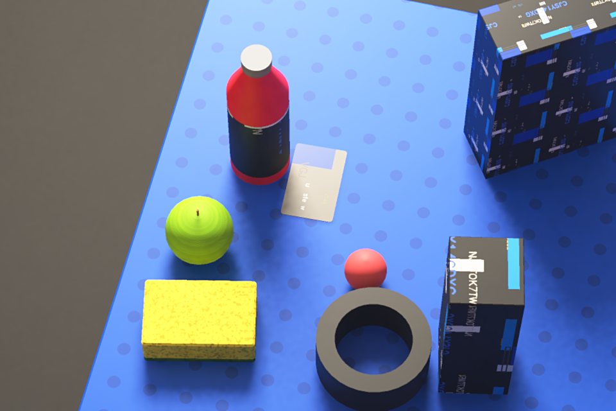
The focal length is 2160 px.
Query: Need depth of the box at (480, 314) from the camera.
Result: 1.96 meters.
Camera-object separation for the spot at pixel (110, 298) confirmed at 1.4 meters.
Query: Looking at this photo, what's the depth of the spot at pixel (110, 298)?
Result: 1.4 meters.
